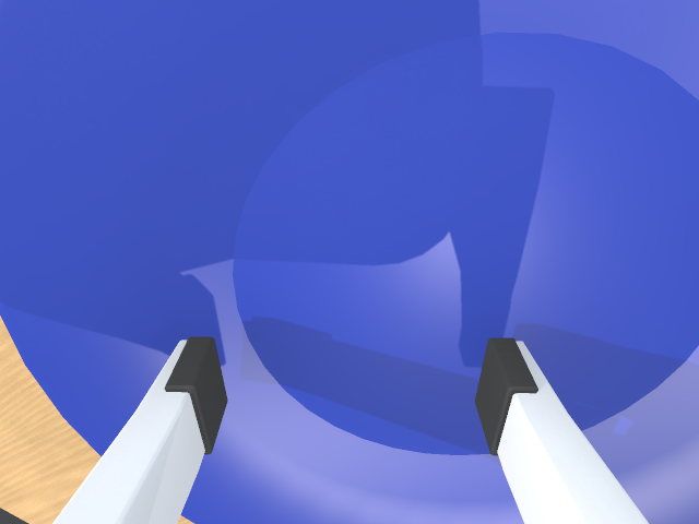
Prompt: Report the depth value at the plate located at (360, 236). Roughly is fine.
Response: 0.11 m.

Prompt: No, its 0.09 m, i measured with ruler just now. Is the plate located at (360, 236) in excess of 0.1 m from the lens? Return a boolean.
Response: False

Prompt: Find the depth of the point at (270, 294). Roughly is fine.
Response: 0.1 m.

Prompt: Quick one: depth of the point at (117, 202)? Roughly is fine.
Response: 0.08 m.

